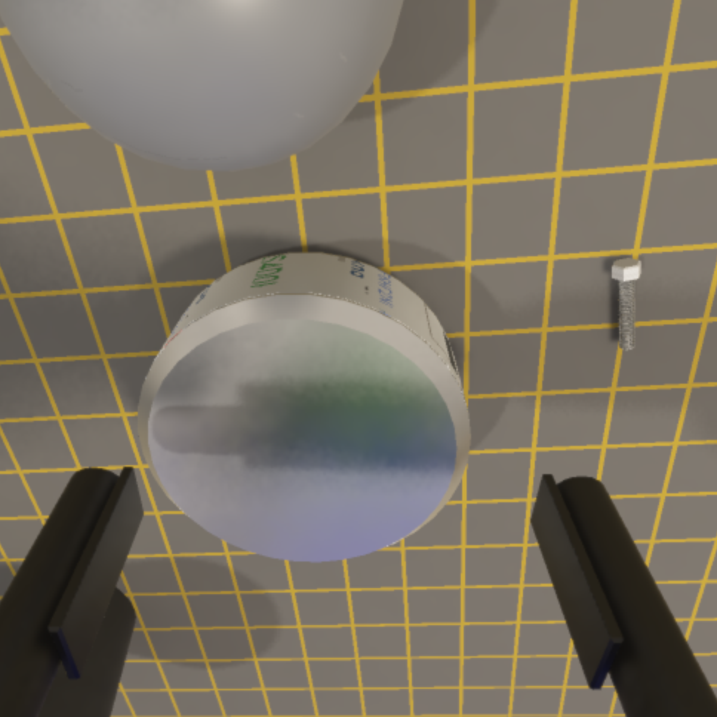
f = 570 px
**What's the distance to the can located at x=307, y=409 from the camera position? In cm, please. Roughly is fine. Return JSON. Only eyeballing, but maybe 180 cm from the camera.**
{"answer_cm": 14}

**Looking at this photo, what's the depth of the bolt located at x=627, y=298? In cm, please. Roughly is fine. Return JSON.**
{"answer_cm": 15}

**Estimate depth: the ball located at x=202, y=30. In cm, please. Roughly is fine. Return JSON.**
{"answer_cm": 7}

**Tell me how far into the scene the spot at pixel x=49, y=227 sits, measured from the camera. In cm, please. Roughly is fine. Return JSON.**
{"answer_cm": 15}

